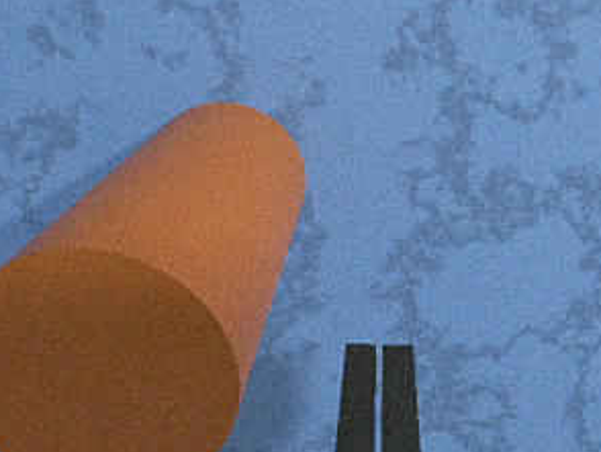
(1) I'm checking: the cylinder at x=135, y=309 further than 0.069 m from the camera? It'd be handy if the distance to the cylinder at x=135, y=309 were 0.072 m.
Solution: Yes.
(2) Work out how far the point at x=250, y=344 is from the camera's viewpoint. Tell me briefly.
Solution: About 0.097 m.
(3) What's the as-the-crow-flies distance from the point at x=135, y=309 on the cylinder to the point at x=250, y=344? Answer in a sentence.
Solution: That's roughly 0.017 m.
